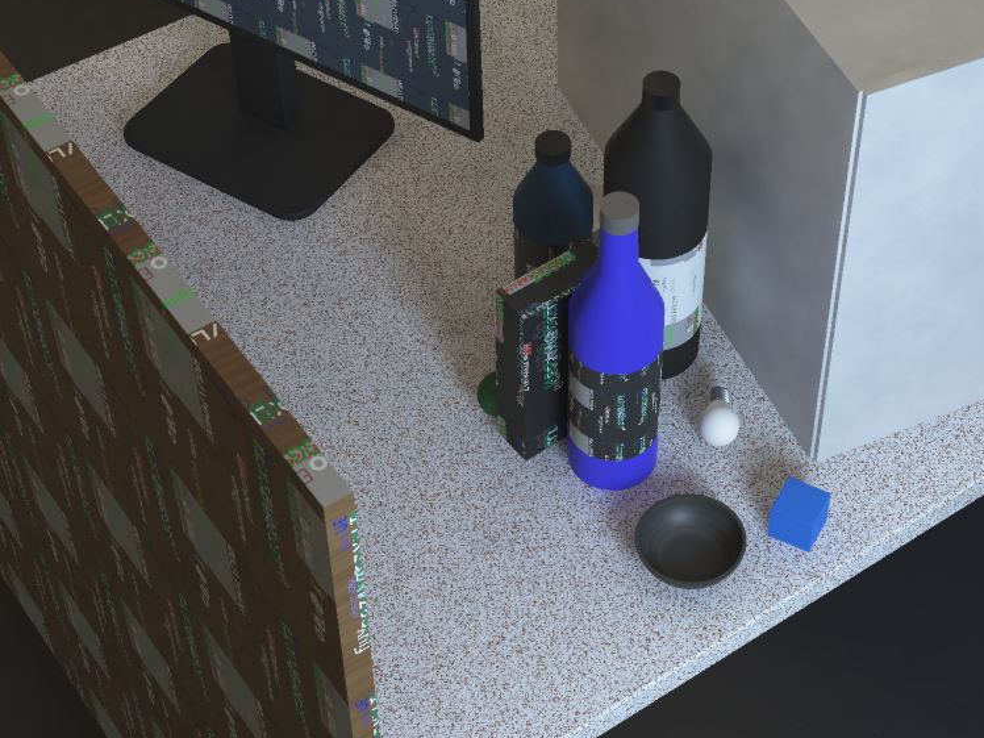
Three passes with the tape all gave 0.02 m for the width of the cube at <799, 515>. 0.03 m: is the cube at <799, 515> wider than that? No
